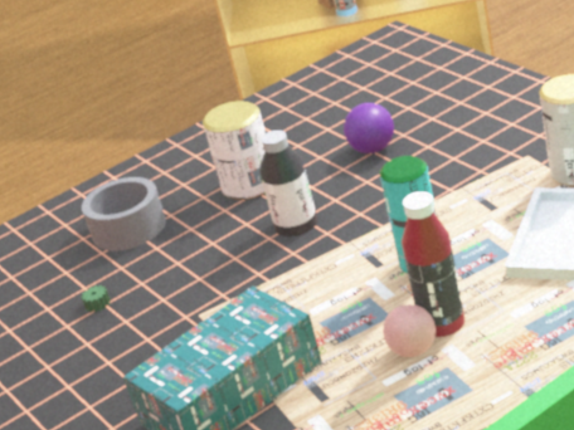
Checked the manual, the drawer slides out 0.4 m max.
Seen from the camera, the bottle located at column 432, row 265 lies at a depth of 1.39 m.
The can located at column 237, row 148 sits 1.72 m from the camera.
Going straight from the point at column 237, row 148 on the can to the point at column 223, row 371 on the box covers 0.43 m.
